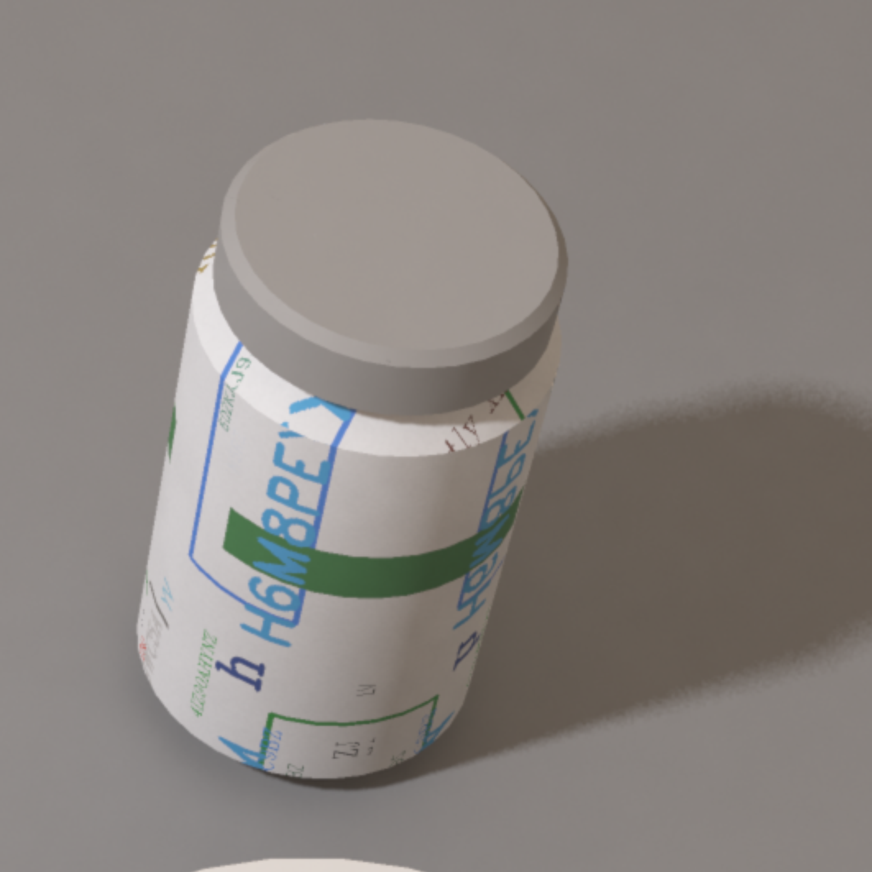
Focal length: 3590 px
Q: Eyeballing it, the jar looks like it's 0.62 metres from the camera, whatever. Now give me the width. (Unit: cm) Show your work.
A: Distance ≈ 59.9 cm
Edge pixels: (171, 419), (526, 479)
Size in pixels = √((526 − 171)² + (479 − 419)²) = 360 px
Physical size = distance × size in pixels / focal length = 59.9 × 360 / 3590 = 6.0 cm
